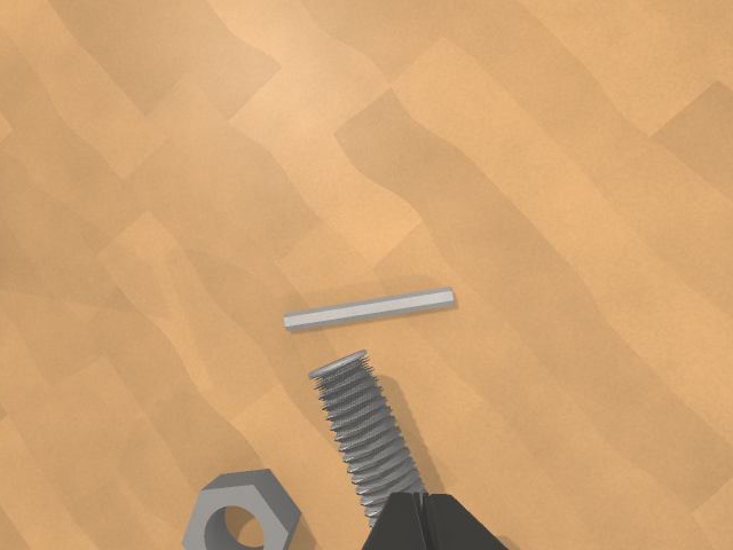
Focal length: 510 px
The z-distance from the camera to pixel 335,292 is 144 millimeters.
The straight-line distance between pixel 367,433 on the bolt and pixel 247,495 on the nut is 39 millimeters.
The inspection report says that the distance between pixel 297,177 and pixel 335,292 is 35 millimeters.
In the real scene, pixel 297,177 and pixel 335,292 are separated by 35 millimeters, point to point.
